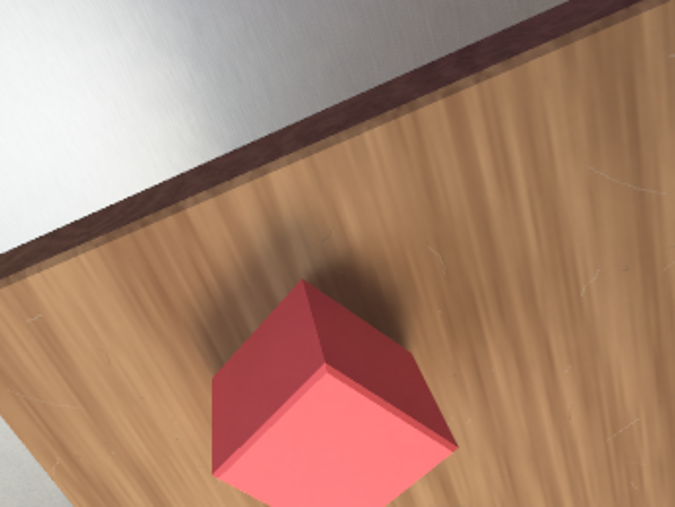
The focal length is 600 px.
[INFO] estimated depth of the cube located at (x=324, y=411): 0.141 meters
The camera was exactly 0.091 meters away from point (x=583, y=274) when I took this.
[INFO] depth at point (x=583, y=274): 0.091 meters
